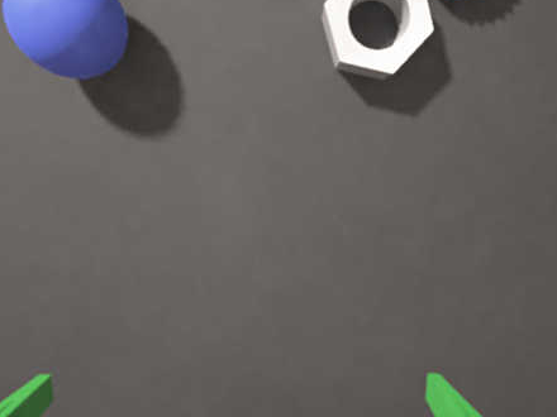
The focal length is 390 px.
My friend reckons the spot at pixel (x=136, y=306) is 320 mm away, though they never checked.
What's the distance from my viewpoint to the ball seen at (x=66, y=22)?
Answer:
142 mm
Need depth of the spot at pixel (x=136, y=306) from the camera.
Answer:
206 mm
